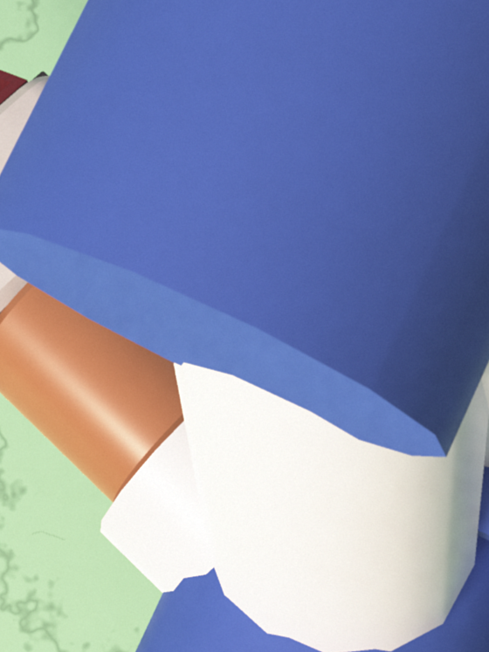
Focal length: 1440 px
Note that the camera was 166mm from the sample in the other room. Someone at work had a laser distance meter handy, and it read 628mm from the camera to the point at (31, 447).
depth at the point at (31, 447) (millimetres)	628
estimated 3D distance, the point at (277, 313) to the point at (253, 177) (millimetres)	24
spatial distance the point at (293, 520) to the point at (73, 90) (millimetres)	134
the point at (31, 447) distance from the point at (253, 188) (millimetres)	401
